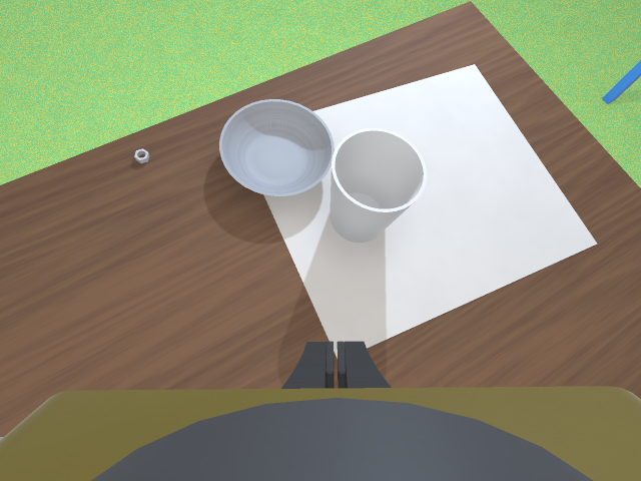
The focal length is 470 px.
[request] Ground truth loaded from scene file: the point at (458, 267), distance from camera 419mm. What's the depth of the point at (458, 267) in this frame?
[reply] The camera is 419mm from the point at (458, 267).
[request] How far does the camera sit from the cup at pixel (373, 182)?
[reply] Depth: 415mm.
